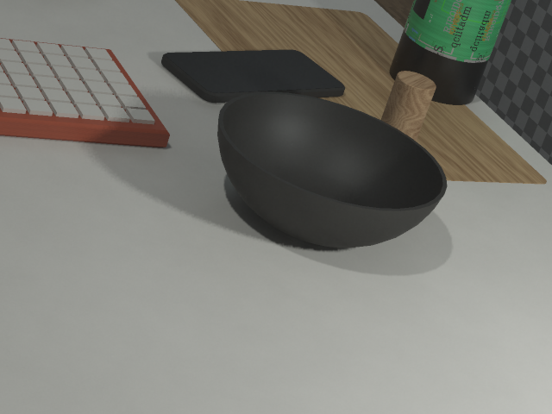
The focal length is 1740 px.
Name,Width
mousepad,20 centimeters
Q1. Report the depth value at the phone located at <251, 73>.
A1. roughly 136.2 centimeters

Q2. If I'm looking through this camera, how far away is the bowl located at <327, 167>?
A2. roughly 123.2 centimeters

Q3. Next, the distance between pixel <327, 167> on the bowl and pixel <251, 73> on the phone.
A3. roughly 16 centimeters

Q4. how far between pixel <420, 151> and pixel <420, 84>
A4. roughly 5.5 centimeters

